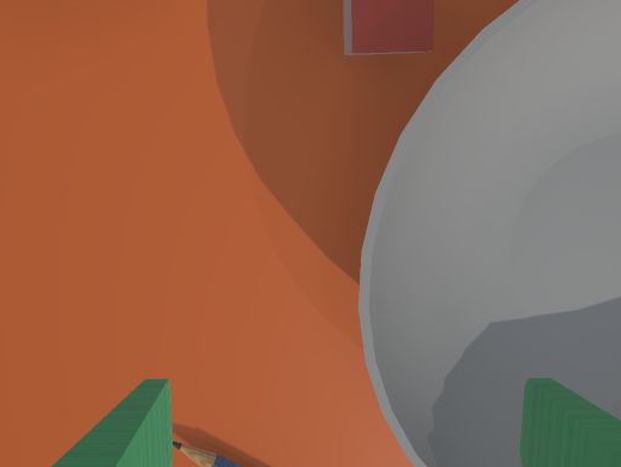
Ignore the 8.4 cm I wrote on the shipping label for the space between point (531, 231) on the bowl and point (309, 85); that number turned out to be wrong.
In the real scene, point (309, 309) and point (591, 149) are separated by 11.2 cm, point to point.
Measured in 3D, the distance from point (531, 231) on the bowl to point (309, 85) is 9.2 cm.
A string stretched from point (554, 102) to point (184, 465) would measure 18.9 cm.
